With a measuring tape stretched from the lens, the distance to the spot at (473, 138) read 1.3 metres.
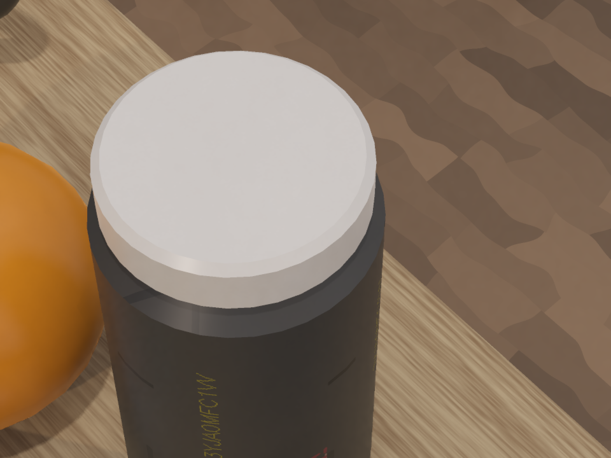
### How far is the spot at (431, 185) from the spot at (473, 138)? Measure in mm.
55 mm.

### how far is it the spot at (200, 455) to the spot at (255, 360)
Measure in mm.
35 mm.

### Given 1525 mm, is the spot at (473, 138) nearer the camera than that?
Yes.

